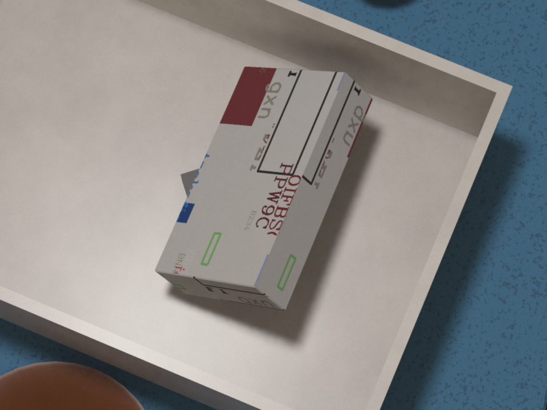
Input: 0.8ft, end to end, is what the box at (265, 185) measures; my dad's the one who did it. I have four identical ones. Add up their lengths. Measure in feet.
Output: 3.2ft
